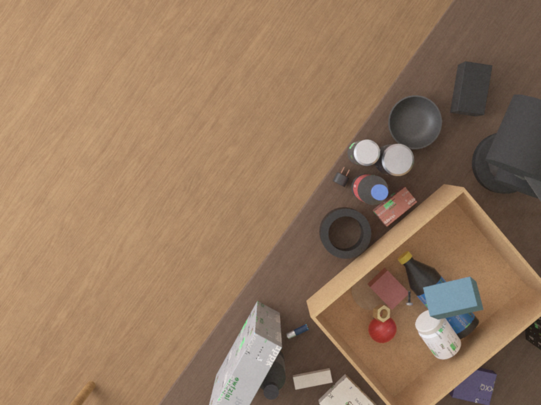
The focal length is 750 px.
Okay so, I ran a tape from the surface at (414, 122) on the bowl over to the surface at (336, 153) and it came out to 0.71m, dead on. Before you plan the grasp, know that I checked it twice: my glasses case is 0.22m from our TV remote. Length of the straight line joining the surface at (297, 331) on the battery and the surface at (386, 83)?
About 0.98m.
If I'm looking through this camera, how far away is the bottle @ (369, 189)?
About 1.47m.
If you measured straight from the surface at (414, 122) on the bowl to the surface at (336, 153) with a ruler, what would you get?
0.71m.
